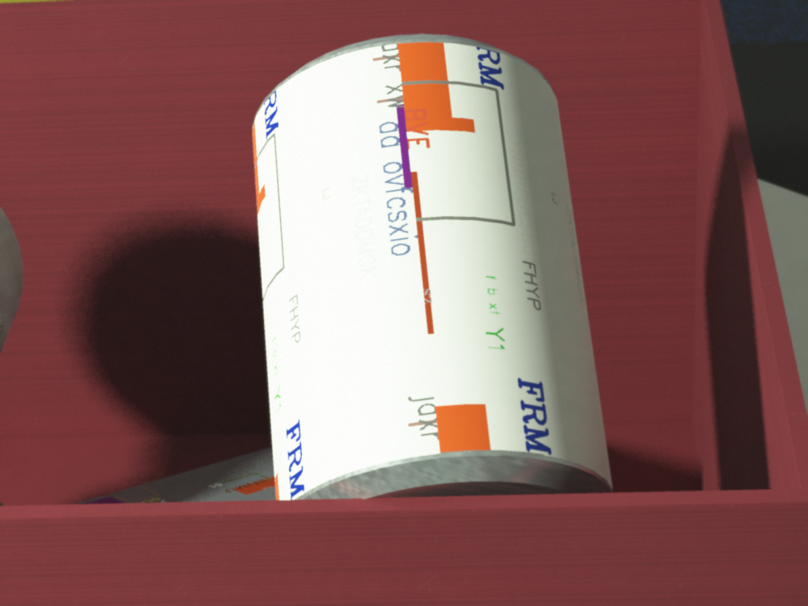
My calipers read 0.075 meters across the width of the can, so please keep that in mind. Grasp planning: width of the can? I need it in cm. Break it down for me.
True span = 7.5 cm (given)
There's nothing to calculate: the width is 7.5 cm.
